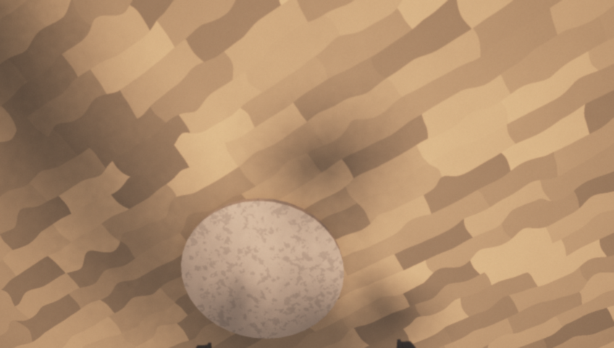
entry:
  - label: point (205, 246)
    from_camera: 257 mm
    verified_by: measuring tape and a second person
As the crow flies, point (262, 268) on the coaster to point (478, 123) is 175 mm.
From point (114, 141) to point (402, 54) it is 188 mm.
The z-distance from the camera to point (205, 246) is 257 mm.
